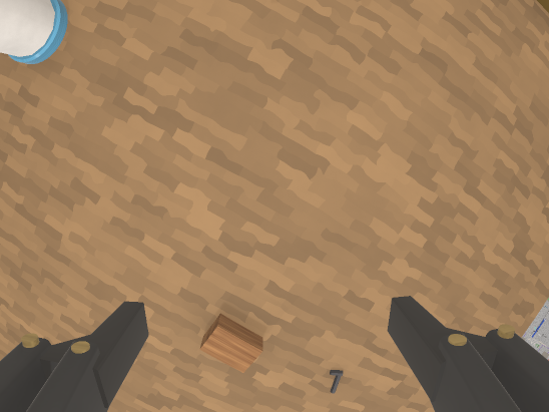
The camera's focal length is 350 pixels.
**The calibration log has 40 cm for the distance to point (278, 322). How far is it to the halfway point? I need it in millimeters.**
200 mm

